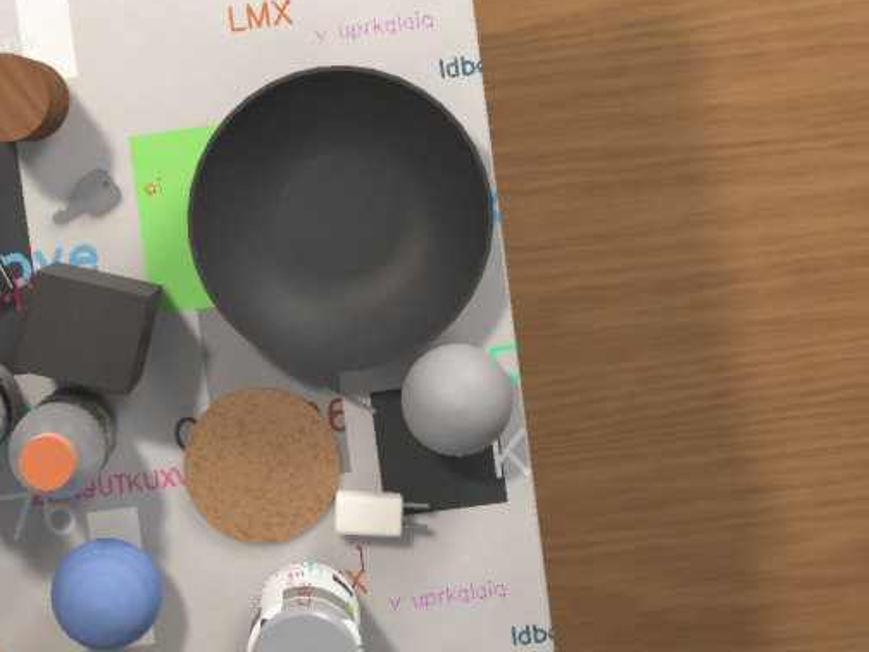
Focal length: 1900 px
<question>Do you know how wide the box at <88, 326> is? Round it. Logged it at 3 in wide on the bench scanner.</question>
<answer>3 in</answer>
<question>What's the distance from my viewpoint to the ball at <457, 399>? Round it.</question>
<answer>About 46 in</answer>
